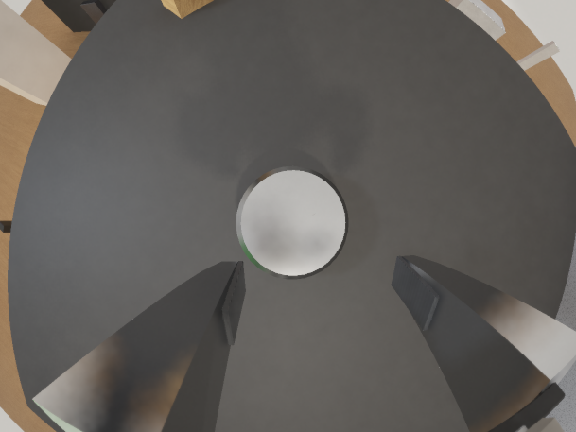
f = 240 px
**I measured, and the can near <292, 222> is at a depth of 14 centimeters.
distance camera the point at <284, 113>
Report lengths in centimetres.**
17 centimeters.

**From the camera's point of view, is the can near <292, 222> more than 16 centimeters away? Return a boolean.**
False

